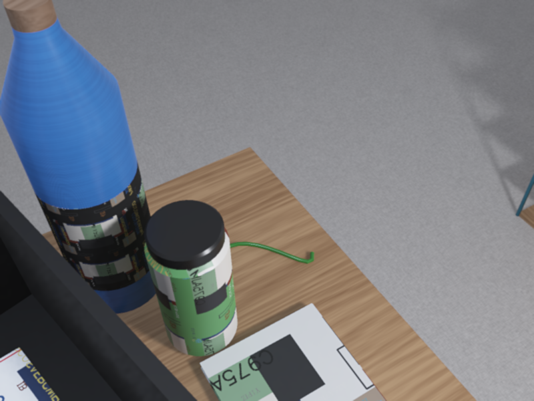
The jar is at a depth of 452 millimetres.
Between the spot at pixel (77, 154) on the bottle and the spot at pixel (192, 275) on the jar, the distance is 124 millimetres.
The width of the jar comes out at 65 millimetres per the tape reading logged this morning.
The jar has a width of 65 millimetres.
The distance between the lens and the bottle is 430 millimetres.
